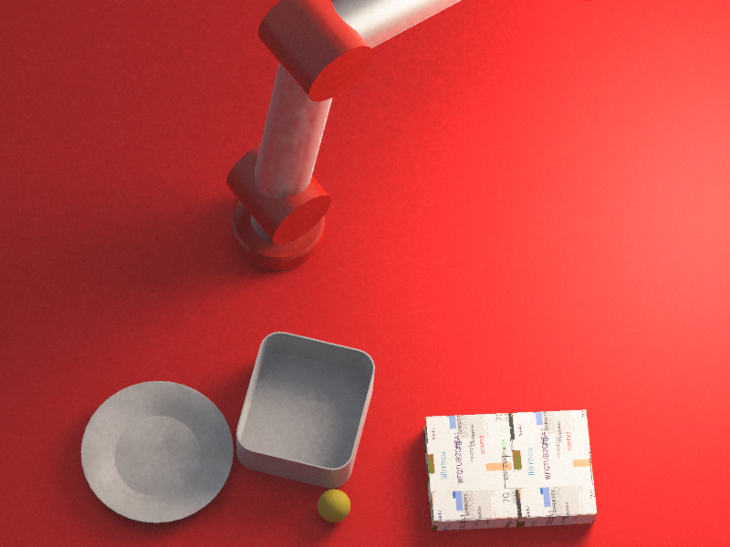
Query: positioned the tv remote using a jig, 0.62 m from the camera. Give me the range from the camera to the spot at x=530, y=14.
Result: 3.75 m
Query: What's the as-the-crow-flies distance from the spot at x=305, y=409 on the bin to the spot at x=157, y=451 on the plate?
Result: 0.2 m
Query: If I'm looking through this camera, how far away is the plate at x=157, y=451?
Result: 3.44 m
